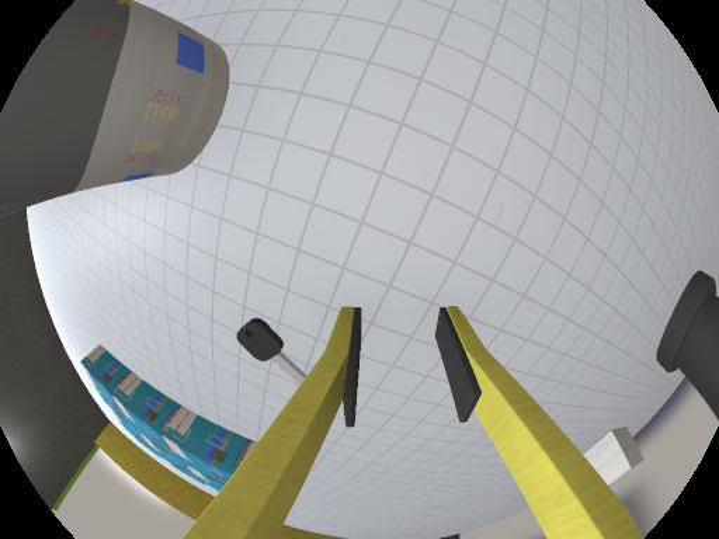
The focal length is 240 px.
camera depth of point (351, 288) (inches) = 3.3
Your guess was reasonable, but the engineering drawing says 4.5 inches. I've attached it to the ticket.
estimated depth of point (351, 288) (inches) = 4.5
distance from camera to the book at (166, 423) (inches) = 6.6
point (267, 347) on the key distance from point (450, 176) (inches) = 5.1
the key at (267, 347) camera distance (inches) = 5.1
